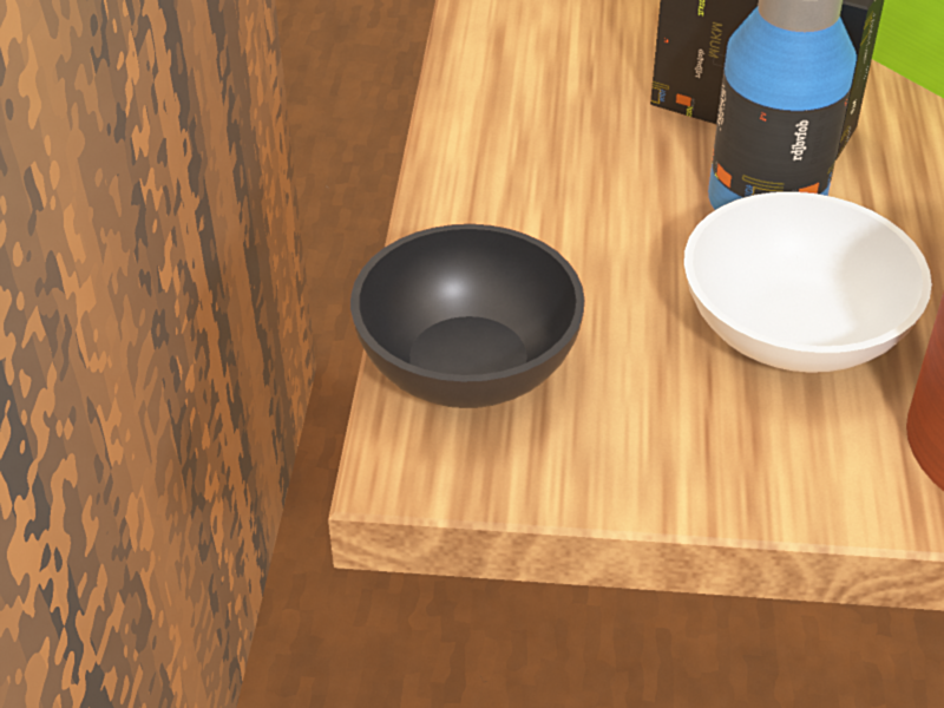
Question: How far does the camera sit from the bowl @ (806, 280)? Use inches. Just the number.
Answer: 22.2

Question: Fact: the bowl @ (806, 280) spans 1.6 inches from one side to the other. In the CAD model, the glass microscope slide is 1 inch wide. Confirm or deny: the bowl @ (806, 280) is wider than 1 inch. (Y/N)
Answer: Y.

